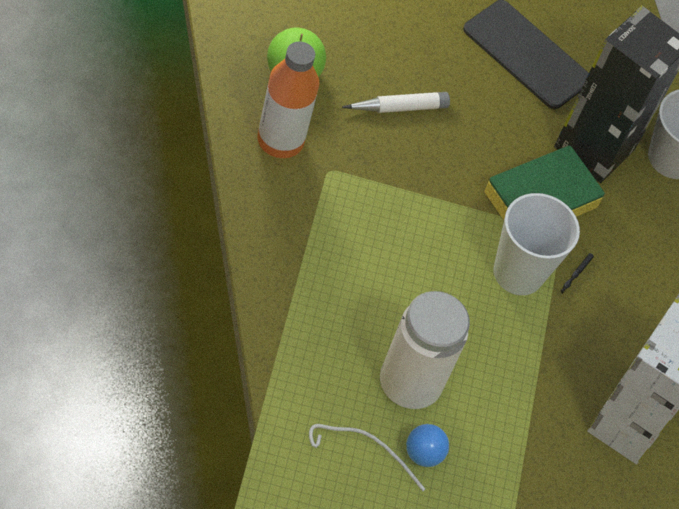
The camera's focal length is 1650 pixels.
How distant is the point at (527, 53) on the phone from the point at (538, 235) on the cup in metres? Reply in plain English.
Between the point at (538, 235) on the cup and the point at (527, 53) on the phone, the distance is 0.28 meters.
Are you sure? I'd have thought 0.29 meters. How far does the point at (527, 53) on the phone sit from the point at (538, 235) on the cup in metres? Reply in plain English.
The distance from the point at (538, 235) on the cup to the point at (527, 53) on the phone is 0.28 meters.
